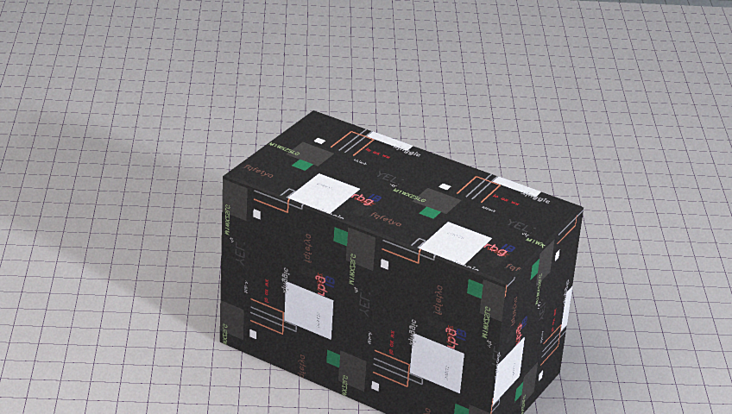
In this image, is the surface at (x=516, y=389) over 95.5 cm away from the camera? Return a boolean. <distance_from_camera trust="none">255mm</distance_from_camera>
false
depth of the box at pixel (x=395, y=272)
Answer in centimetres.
69.3 cm
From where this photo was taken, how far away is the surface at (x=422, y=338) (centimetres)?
70.1 cm
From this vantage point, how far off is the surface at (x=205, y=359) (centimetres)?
75.3 cm
